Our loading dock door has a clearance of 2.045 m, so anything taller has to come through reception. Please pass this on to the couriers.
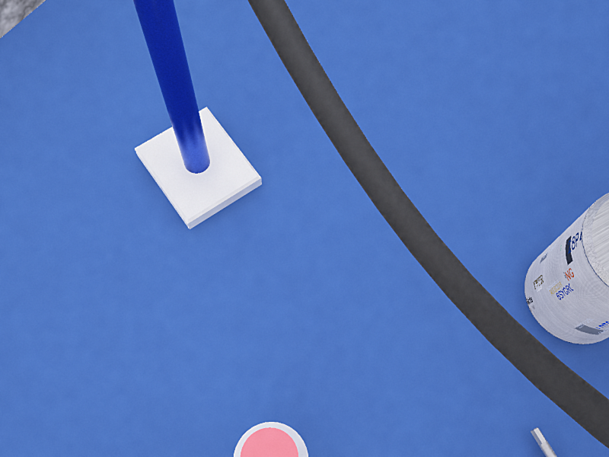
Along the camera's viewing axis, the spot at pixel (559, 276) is 0.417 m out.
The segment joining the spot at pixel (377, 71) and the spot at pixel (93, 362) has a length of 0.324 m.
